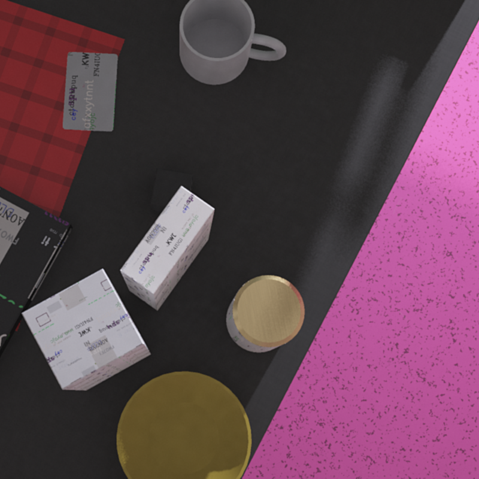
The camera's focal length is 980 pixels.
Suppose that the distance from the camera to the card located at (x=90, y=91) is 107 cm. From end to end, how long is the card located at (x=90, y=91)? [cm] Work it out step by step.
Depth ≈ 107.0 cm, as given
Edge pixels: (87, 129), (92, 53)
Size in pixels = √((92 − 87)² + (129 − 53)²) = 76 px
True size = depth × size in pixels ÷ focal length = 107.0 × 76 ÷ 980 = 8.3 cm
